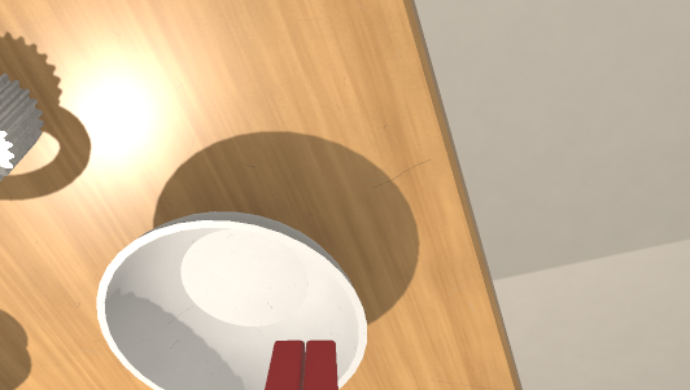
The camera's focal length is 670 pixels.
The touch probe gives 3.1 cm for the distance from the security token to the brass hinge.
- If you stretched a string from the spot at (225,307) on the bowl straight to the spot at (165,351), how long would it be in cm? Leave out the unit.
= 2.9
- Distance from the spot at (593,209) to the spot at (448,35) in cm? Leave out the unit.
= 43.8
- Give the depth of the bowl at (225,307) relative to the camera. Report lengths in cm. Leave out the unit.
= 27.3
